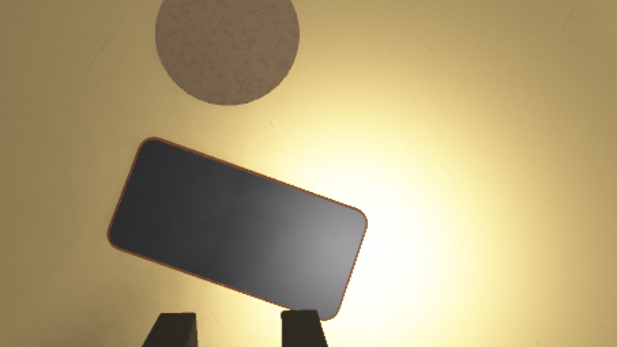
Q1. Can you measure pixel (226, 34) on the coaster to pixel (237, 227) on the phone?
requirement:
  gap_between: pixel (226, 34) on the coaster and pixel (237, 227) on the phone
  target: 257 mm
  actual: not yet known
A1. ~129 mm.

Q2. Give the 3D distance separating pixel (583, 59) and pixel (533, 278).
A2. ~157 mm.

